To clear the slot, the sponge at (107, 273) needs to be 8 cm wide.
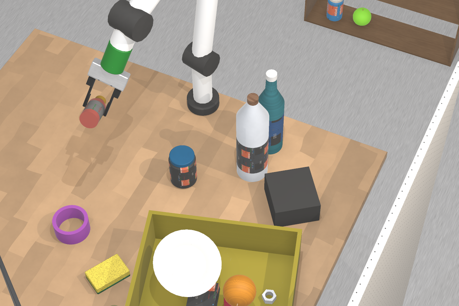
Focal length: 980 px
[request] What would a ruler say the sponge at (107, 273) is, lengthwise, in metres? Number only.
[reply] 0.1
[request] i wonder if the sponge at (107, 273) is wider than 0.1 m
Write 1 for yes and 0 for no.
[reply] 0
